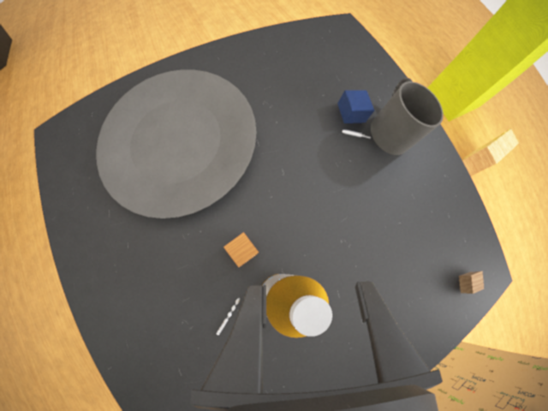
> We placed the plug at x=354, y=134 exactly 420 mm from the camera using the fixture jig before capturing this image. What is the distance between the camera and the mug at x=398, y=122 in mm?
355 mm
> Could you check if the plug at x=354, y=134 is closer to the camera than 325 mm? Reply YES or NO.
NO
